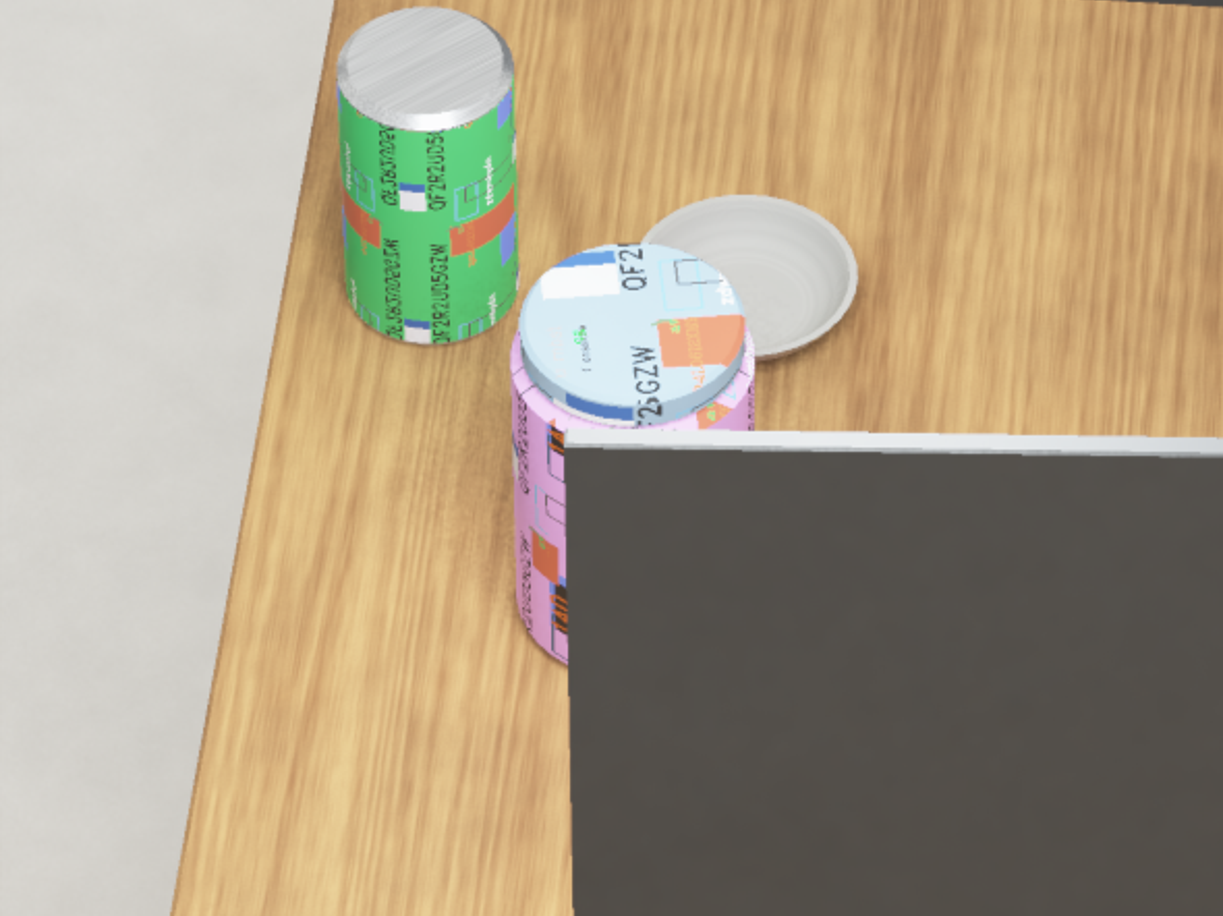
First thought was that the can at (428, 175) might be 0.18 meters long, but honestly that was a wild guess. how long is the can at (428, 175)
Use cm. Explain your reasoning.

Depth ≈ 320.2 cm
Edge pixels: (422, 7), (436, 342)
Apparent size = √((436 − 422)² + (342 − 7)²) = 335 px
Focal length ≈ 8520 px
Physical size = depth × apparent size / focal length = 320.2 × 335 / 8520 = 12.6 cm
